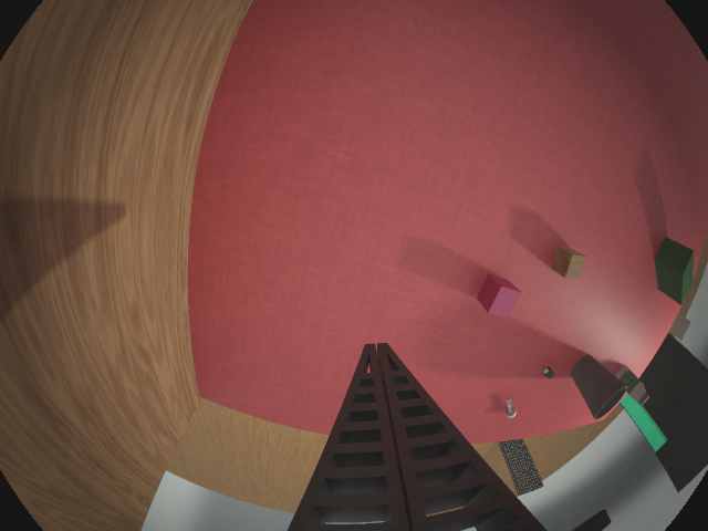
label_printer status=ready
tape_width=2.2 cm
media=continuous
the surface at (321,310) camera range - 24.5 cm.
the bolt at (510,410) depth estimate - 30.8 cm.
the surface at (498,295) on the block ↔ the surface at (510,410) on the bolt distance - 25.8 cm.
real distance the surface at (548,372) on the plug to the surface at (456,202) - 30.8 cm.
